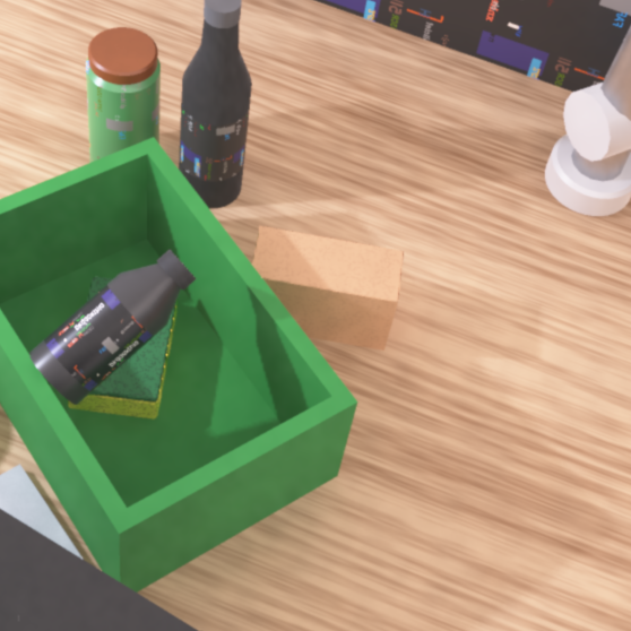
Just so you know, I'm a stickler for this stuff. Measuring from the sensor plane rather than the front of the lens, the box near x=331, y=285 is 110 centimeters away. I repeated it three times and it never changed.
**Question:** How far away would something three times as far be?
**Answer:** 330 centimeters

